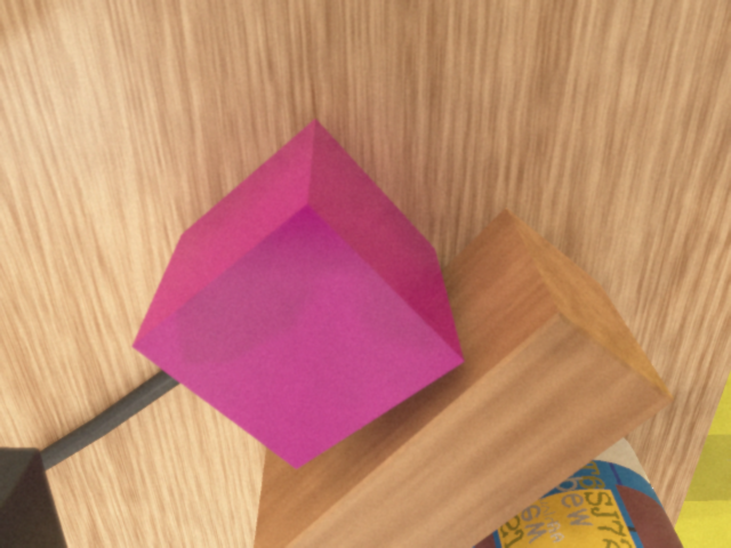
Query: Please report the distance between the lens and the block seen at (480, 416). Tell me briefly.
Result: Maybe 120 millimeters.
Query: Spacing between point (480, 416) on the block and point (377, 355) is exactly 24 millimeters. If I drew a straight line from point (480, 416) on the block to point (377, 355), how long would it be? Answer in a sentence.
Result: You said it's 24 millimeters.
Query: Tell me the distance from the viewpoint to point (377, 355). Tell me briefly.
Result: Depth: 114 millimeters.
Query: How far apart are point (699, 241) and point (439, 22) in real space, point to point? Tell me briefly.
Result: Straight line: 81 millimeters.
